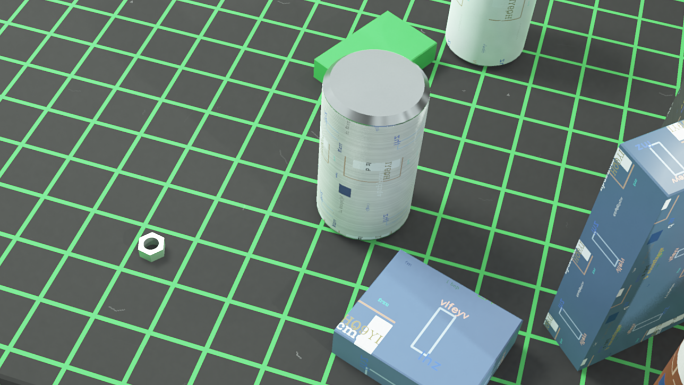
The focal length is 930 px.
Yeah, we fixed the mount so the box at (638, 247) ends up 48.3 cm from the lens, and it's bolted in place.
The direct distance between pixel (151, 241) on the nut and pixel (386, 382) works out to 18.6 cm.
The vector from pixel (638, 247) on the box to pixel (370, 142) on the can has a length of 16.7 cm.
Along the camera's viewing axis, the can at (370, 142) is 55.8 cm out.
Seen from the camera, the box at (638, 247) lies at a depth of 48.3 cm.
